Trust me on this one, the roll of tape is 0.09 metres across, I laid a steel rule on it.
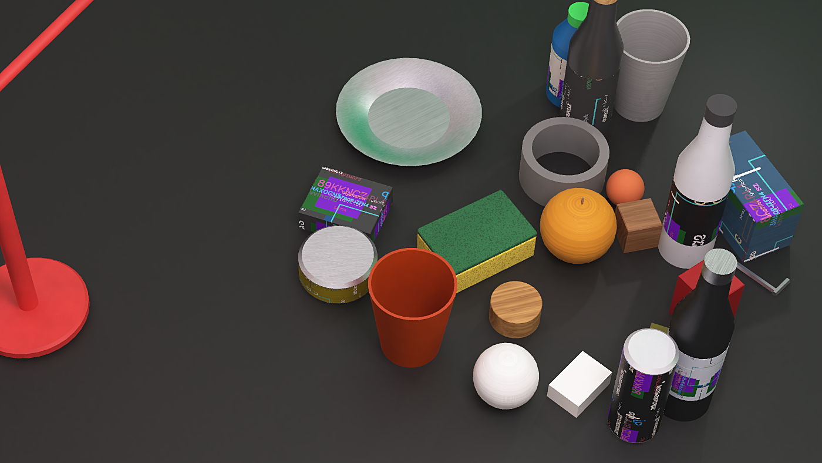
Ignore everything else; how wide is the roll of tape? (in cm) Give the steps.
True size ~ 9.0 cm, as given
Answer: 9.0 cm
